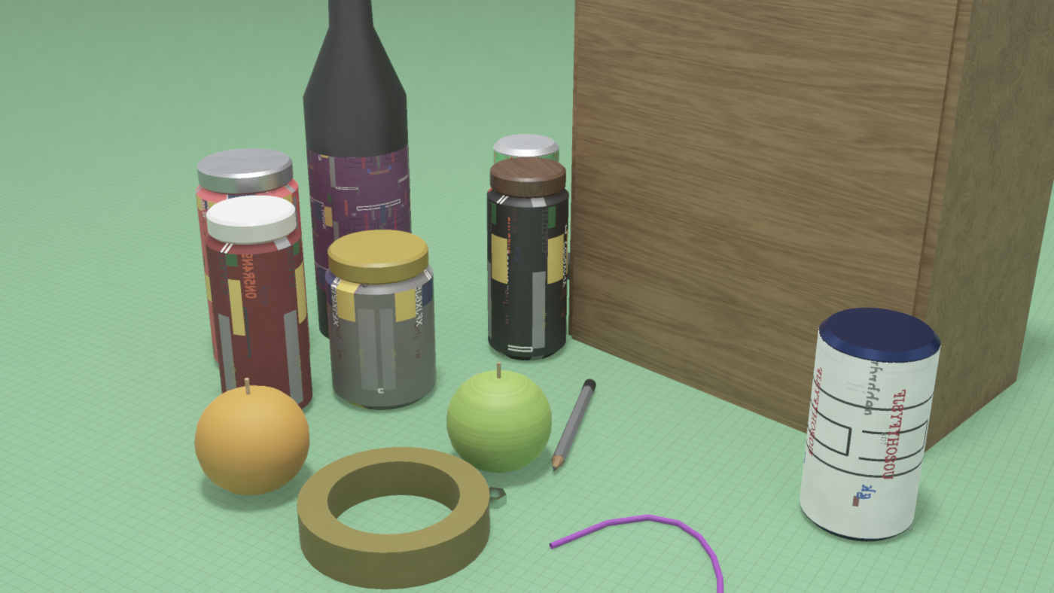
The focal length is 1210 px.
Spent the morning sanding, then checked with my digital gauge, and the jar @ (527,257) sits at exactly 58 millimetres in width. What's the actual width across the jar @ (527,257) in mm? 58 millimetres
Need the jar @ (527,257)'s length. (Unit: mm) 150 millimetres
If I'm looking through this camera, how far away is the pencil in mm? 801 millimetres
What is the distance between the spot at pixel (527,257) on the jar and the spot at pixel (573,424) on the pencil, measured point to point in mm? 133 millimetres
